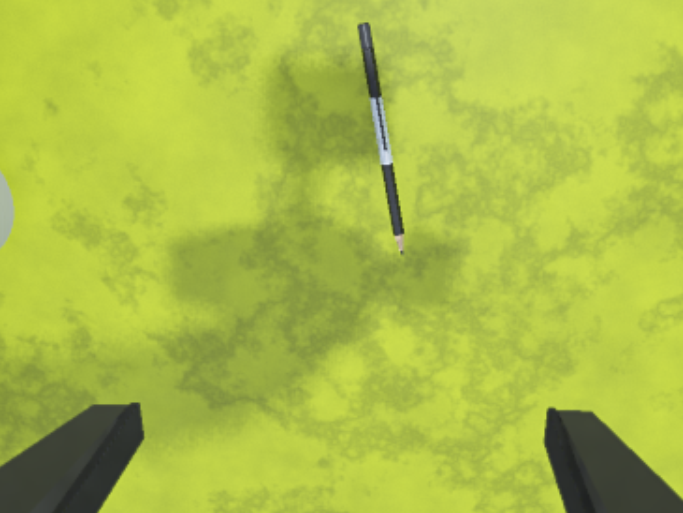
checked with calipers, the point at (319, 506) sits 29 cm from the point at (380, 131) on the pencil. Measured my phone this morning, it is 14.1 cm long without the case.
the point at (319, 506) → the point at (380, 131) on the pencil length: 29 cm
